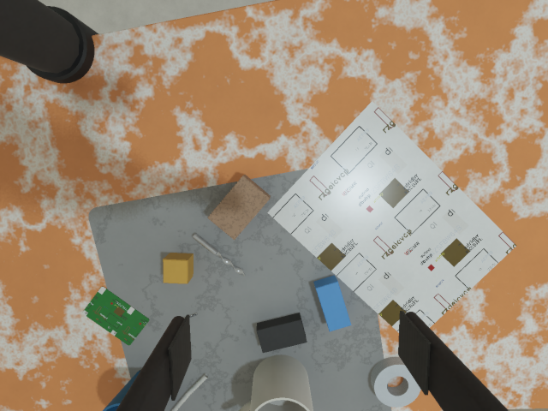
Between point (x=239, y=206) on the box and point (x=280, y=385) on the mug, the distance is 9.5 inches.
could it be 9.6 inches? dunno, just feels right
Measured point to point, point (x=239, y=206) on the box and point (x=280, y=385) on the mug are 9.5 inches apart.
